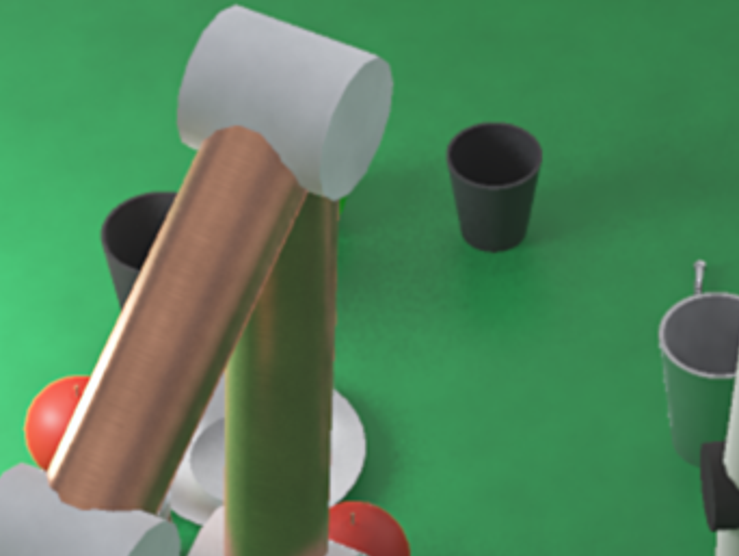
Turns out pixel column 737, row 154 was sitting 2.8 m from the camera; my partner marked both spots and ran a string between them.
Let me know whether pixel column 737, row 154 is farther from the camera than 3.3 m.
no
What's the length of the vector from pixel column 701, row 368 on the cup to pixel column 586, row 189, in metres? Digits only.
0.2
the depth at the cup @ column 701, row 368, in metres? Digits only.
2.63
